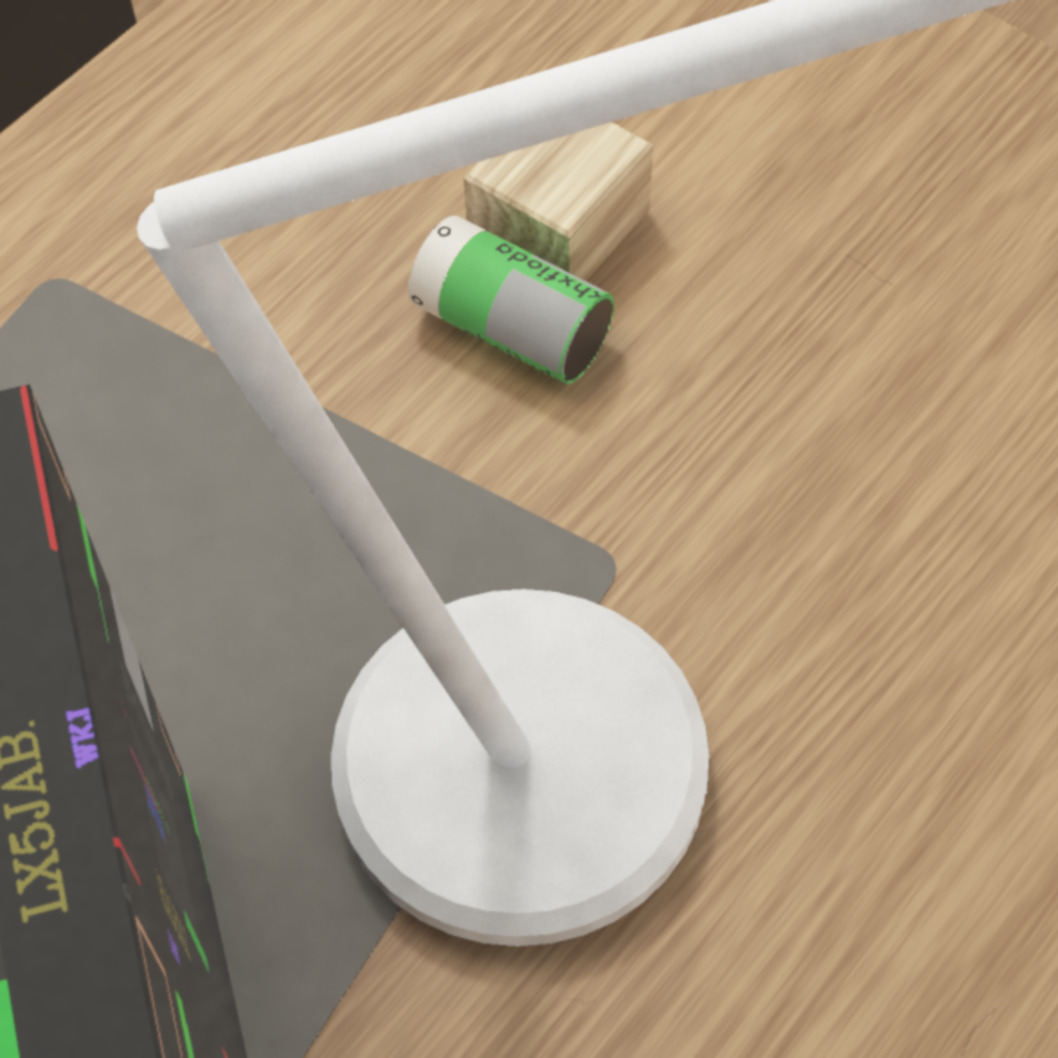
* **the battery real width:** 1.2 inches
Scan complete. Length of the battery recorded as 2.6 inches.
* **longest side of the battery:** 2.6 inches
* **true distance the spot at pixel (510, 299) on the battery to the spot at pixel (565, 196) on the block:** 1.6 inches
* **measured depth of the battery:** 26.2 inches
